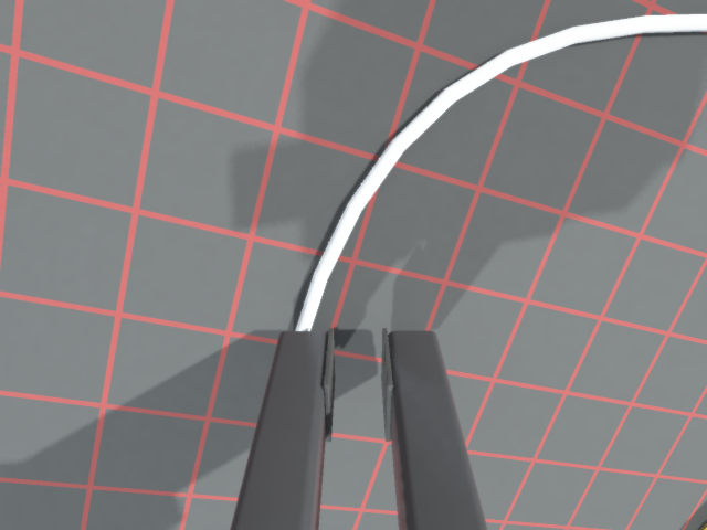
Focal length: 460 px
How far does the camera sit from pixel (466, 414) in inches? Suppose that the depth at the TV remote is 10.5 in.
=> 6.2 in.
